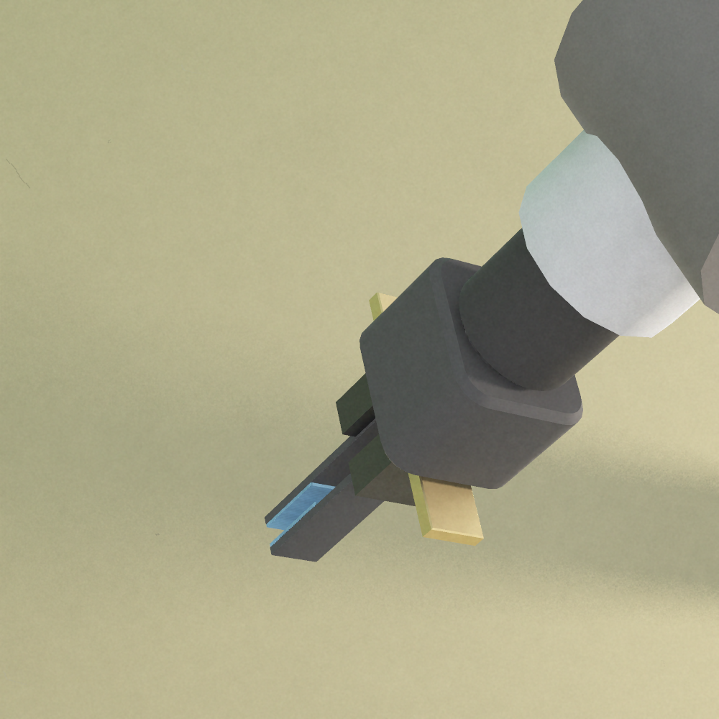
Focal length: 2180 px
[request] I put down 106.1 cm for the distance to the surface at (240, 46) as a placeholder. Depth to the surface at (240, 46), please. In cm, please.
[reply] 136.3
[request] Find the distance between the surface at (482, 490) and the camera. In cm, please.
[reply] 117.2
